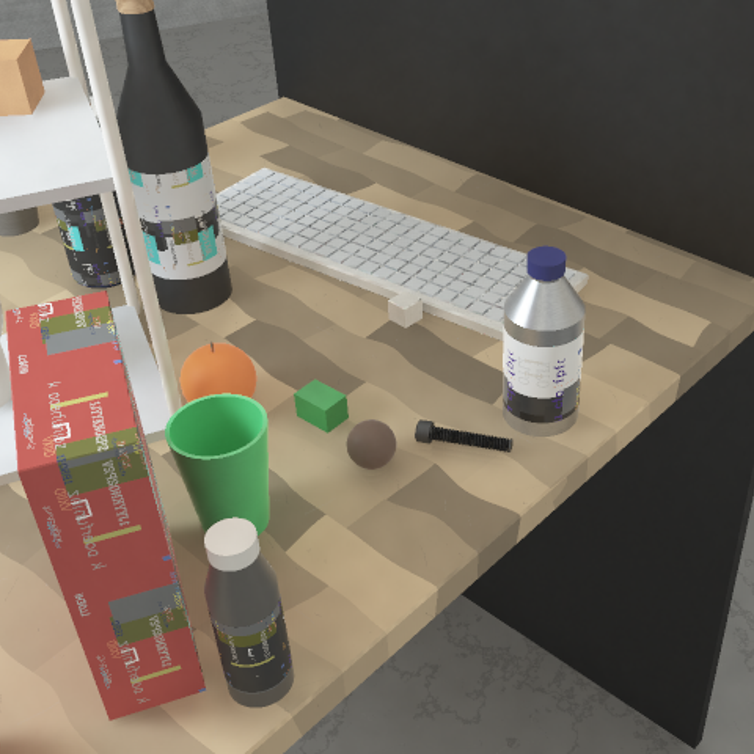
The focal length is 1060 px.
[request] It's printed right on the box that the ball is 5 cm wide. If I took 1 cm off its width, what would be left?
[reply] 4 cm
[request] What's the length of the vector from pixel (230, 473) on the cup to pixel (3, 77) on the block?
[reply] 48.3 cm
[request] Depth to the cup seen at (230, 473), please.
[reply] 99.9 cm
